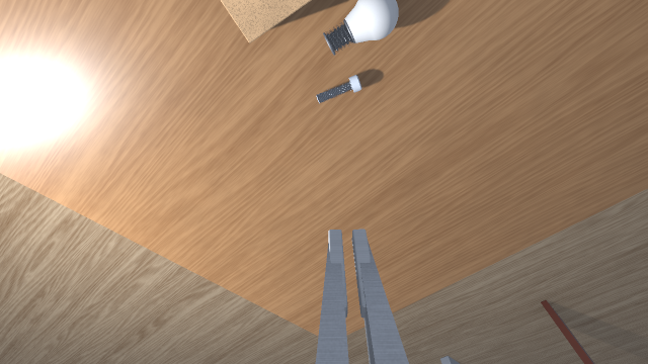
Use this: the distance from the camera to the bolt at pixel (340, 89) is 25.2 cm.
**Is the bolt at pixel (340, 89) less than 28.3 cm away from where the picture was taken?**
yep

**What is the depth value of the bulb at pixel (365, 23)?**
about 20.6 cm

